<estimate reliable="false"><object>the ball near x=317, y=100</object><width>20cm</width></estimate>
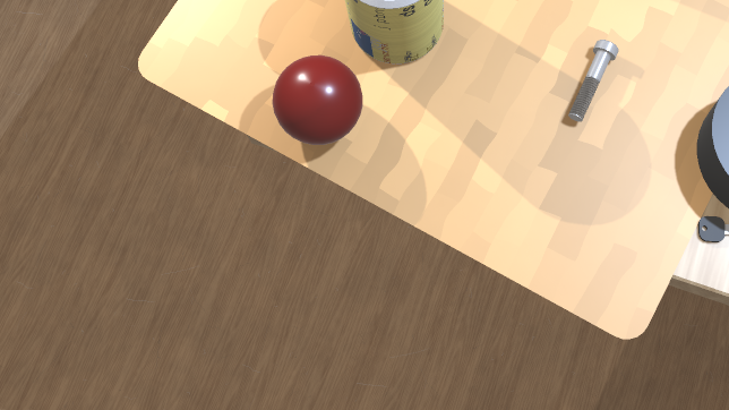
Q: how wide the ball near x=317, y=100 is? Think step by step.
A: Depth ≈ 74.8 cm
Edge pixels: (273, 100), (362, 100)
Span in pixels = 362 − 273 = 89 px
Focal length ≈ 1030 px
Actual span = depth × span in pixels ÷ focal length = 74.8 × 89 ÷ 1030 = 6.5 cm
